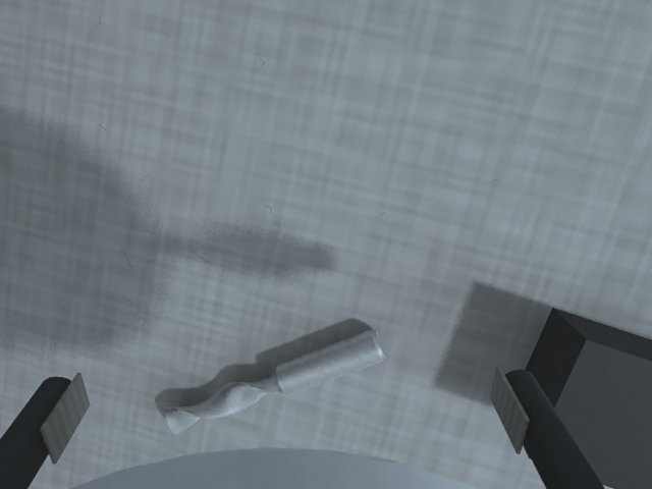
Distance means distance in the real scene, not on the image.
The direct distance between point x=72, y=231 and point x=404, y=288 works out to 5.1 in.
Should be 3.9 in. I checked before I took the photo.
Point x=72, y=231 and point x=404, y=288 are 3.9 in apart.
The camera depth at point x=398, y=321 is 5 in.
